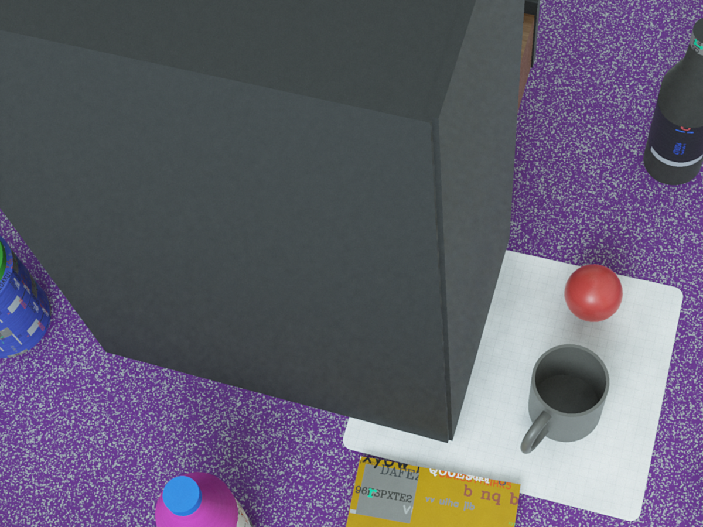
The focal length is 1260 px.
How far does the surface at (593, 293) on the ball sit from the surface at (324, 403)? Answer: ~27.9 centimeters
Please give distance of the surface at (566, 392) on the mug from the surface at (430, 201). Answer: I get 51.2 centimeters.
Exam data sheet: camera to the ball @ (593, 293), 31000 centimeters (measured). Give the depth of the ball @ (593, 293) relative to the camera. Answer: Roughly 120.7 centimeters. The 31000 centimeters figure must have the wrong number or unit.
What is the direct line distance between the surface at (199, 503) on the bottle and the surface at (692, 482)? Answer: About 46.8 centimeters, straight-line.
